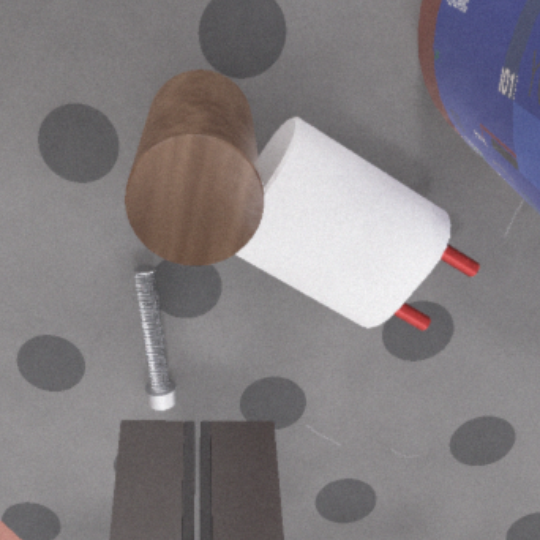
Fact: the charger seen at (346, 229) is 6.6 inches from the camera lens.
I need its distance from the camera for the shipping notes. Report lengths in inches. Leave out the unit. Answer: 6.6
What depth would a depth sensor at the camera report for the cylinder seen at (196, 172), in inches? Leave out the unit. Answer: 5.1
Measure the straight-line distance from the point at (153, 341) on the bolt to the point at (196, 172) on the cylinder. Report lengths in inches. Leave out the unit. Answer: 3.2
